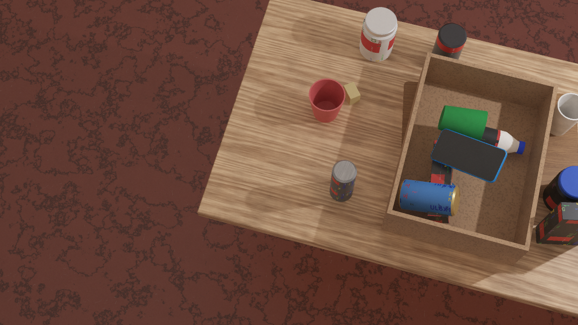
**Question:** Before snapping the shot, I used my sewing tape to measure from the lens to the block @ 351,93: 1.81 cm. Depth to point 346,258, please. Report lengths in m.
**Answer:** 2.44 metres

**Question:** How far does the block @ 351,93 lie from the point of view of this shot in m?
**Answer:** About 1.81 metres, going by the photo. Is 1.81 cm a typo?

